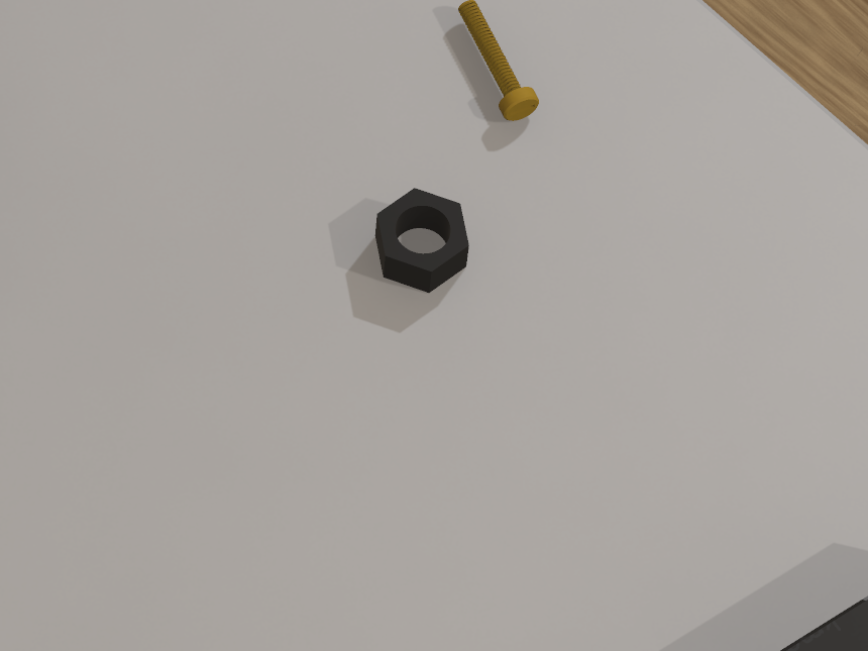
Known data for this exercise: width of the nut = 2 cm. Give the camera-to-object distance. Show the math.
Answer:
Actual size ~ 2.0 cm (your figure)
Opposite edges: (377, 249), (465, 231)
Apparent size = sqrt((465 - 377)**2 + (249 - 231)**2) = 90 px
Focal length ~ 4000 px
Distance from the camera = focal length * actual size / apparent size = 4000 * 2.0 / 90 = 88.9 cm
